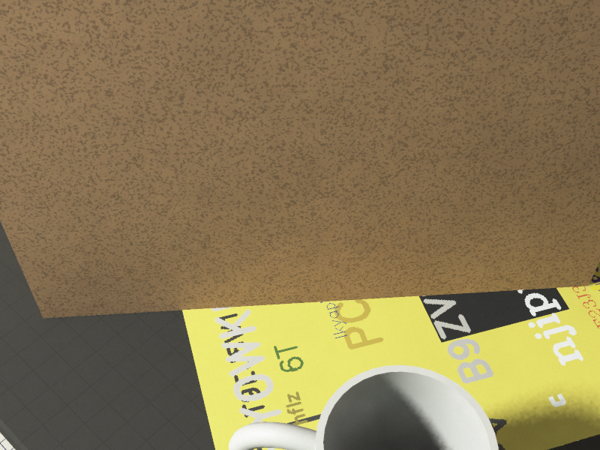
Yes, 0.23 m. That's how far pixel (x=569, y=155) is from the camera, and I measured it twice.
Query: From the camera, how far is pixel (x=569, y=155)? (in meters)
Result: 0.23
